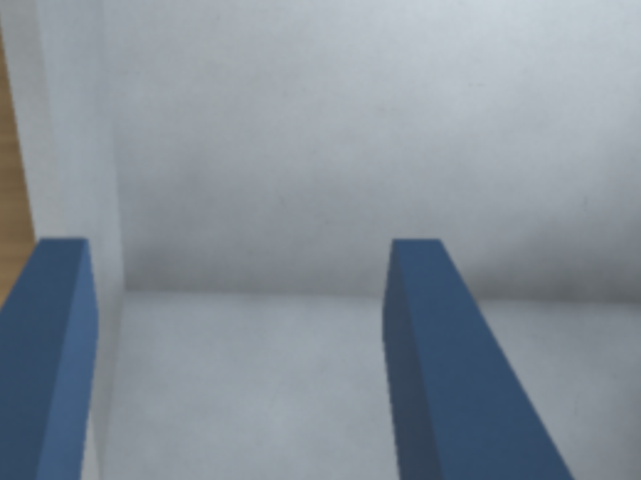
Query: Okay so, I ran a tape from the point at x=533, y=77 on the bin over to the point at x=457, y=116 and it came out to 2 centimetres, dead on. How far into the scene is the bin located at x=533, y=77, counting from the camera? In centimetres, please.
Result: 23.4 centimetres
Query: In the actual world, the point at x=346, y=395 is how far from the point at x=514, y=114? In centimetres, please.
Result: 8.5 centimetres
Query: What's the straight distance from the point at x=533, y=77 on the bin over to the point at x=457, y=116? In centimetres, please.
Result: 2 centimetres
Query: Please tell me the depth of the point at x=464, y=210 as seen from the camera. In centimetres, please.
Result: 26.6 centimetres
